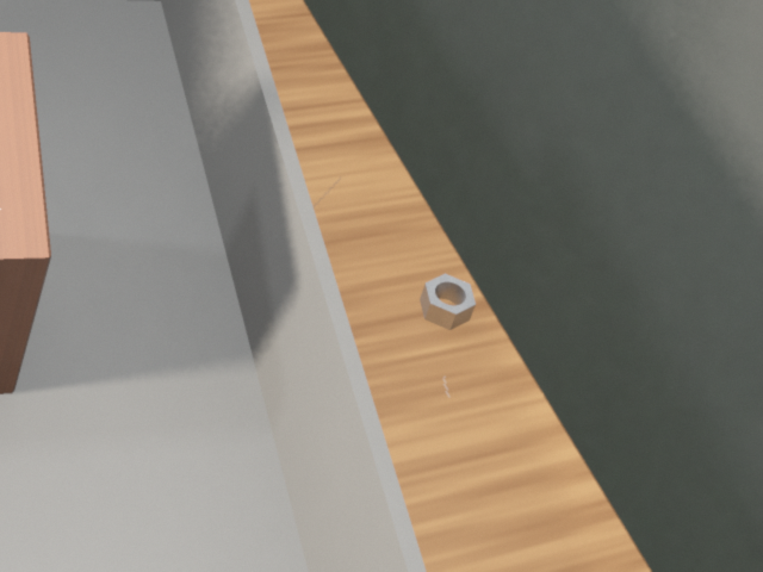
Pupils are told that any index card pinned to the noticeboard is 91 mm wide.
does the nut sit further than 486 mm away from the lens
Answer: Yes.
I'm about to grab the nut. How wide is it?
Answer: 18 mm.
